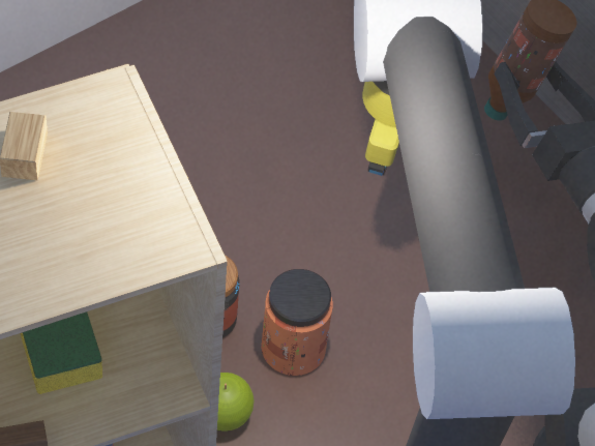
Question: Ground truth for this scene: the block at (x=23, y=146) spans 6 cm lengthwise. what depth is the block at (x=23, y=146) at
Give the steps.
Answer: Physical span ≈ 6.0 cm, as given
Edges: (17, 177), (29, 114)
Span in pixels = √((29 - 17)² + (177 - 114)²) = 64 px
Focal length ≈ 1770 px
Depth = focal length × physical span / span in pixels = 1770 × 6.0 / 64 = 165.9 cm
